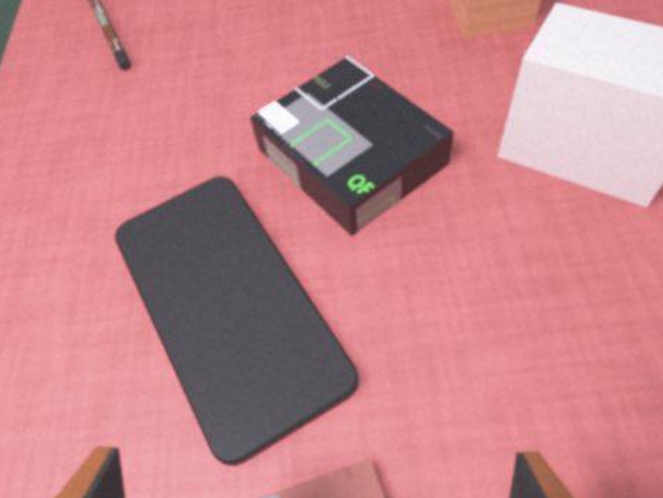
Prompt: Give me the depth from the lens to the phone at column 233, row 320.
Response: I'd estimate 276 millimetres.

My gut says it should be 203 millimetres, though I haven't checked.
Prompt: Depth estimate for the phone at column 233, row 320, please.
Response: I'd estimate 276 millimetres.

